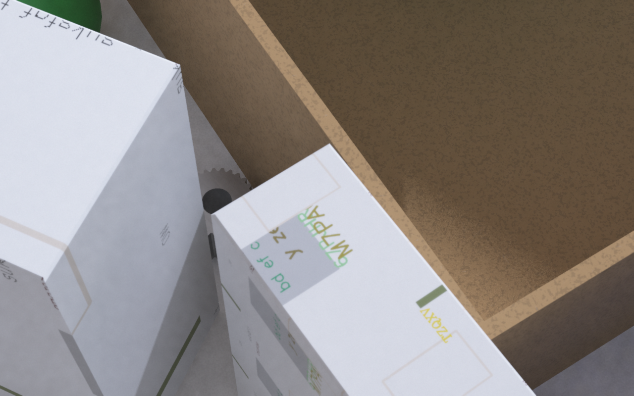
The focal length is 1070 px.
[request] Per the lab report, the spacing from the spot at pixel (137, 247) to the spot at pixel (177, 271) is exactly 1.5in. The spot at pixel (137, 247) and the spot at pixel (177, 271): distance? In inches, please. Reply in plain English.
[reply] Going straight from the spot at pixel (137, 247) to the spot at pixel (177, 271) covers 1.5in.
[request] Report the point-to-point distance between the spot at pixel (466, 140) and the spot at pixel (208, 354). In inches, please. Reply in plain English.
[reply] Going straight from the spot at pixel (466, 140) to the spot at pixel (208, 354) covers 4.5in.
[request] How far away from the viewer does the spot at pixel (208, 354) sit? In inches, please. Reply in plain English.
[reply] The spot at pixel (208, 354) sits 13.1in from the camera.
